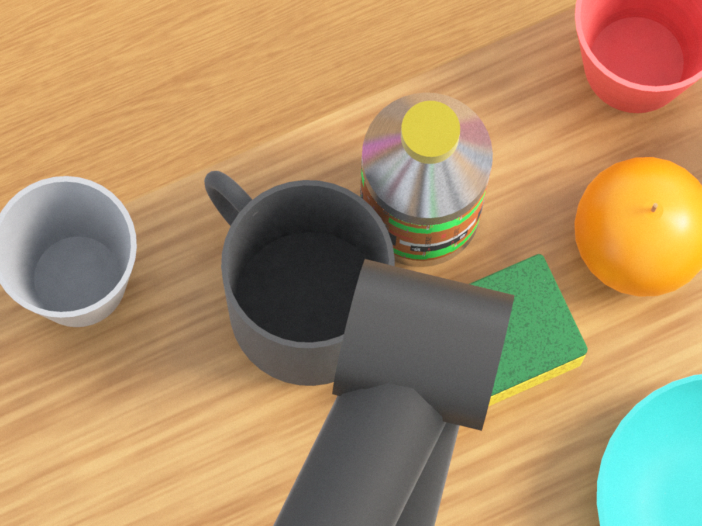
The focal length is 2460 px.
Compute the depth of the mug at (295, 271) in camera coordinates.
140 cm

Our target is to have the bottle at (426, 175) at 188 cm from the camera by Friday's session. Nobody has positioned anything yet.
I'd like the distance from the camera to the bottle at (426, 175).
128 cm

